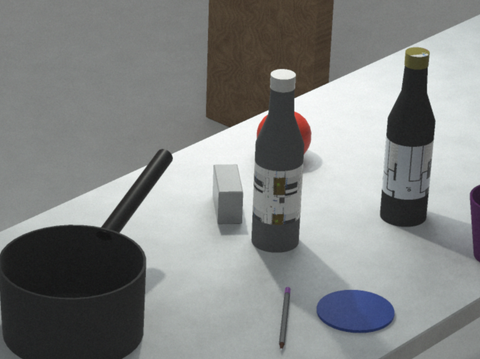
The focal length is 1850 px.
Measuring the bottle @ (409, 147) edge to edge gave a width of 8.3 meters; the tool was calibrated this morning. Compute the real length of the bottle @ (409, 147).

0.24 meters

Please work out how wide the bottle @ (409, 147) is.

That 8.3 meters doesn't fit this picture. I'd estimate 0.06 meters.

